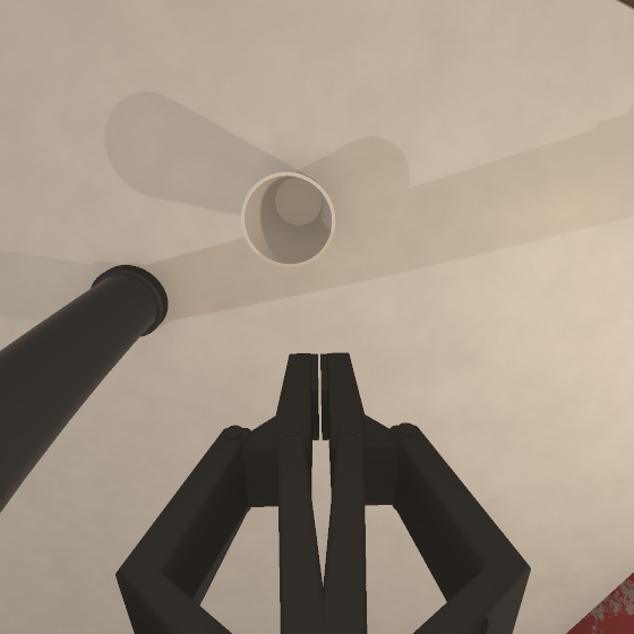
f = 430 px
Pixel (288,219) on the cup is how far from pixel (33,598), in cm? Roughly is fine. ~85 cm
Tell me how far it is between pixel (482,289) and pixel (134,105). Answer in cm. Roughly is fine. My estimate is 44 cm.
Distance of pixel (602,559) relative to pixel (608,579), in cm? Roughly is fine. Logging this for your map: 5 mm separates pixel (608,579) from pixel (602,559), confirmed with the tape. About 5 cm, going by the photo. Is 5 mm a typo?
